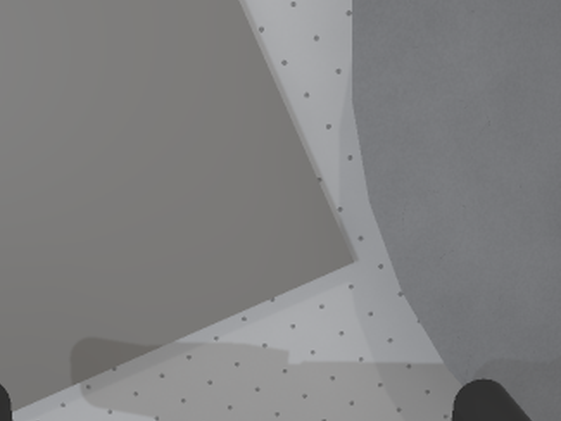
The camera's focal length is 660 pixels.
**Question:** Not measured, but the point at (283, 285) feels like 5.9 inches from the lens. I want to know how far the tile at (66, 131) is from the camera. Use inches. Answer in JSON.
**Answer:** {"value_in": 6.4}

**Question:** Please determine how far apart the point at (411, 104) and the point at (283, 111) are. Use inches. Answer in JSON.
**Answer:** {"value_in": 1.2}

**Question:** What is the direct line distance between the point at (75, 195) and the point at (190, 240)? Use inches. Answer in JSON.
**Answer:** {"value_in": 1.2}

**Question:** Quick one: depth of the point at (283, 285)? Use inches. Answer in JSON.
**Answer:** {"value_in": 6.7}

